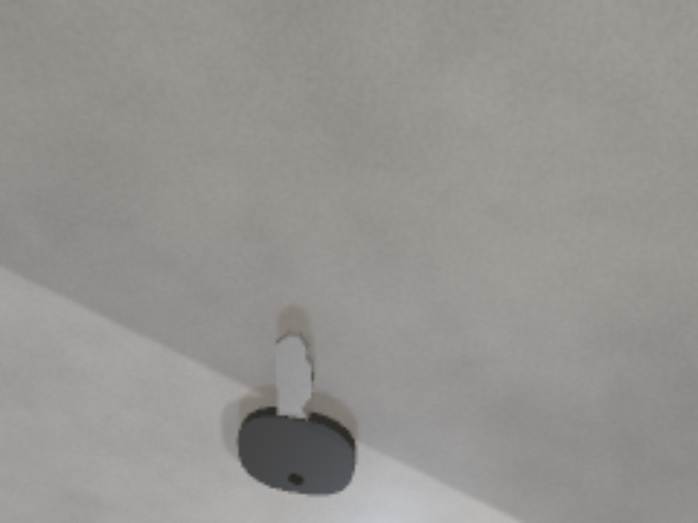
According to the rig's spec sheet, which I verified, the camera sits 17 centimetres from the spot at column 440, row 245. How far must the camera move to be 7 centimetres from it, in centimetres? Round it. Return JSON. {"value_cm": 10}
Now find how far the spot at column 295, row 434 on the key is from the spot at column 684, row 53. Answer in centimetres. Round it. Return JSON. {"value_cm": 14}
